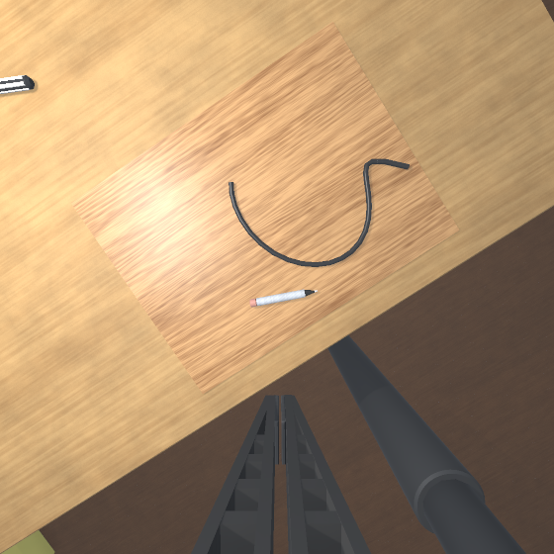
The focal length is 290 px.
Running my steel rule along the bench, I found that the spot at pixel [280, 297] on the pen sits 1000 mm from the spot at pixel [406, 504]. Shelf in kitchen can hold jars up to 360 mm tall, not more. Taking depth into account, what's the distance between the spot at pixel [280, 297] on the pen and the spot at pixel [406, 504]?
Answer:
1000 mm
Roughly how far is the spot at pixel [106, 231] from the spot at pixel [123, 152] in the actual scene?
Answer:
Approx. 75 mm
